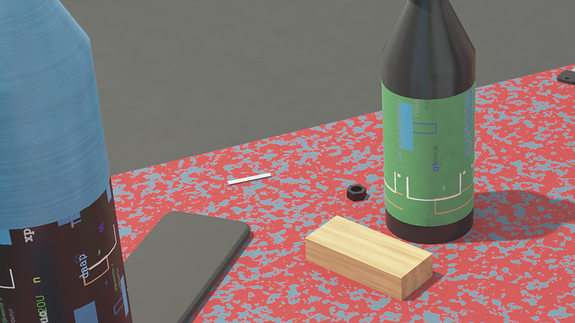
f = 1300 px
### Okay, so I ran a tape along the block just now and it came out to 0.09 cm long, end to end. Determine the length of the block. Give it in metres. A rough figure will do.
Roughly 0.09 meters. The 0.09 cm figure must have the wrong number or unit.

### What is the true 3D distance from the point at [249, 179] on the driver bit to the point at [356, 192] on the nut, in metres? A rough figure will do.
Roughly 0.09 meters.

